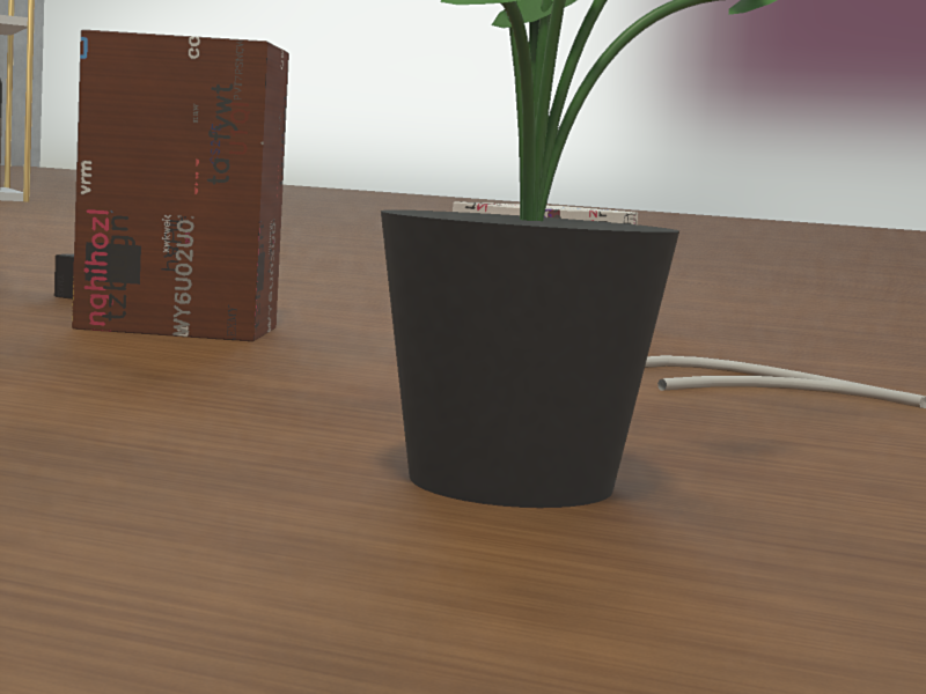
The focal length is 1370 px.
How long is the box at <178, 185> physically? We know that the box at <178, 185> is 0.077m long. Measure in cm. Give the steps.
Real size = 7.7 cm, as given
No estimate is needed, so the answer is 7.7 cm.
